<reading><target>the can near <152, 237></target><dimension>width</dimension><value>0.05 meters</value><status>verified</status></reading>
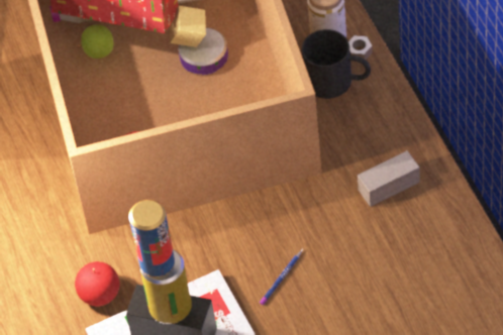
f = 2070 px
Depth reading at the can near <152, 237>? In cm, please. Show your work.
Actual size ≈ 5.0 cm (as stated)
Opposite edges: (135, 241), (168, 235)
Apparent size = √((168 − 135)² + (241 − 235)²) = 34 px
Distance from the camera = focal length × actual size ÷ apparent size = 2070 × 5.0 ÷ 34 = 304.4 cm
